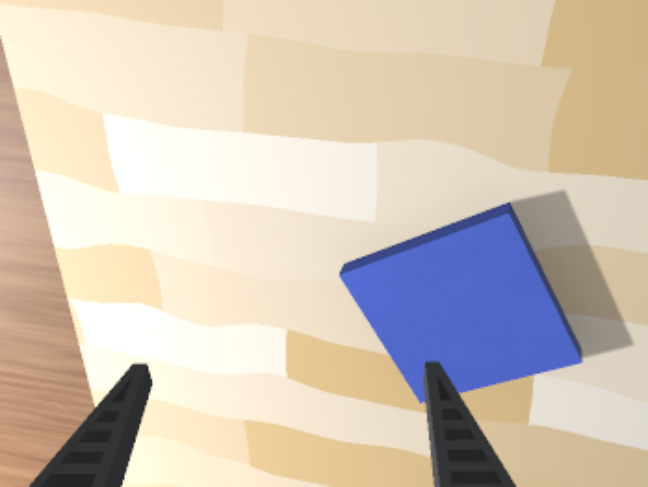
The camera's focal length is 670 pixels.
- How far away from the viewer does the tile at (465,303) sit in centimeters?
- 20 cm
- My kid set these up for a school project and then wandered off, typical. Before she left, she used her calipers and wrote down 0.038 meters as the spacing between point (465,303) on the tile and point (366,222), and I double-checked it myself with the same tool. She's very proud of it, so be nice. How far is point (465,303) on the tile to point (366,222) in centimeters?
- 3.8 cm
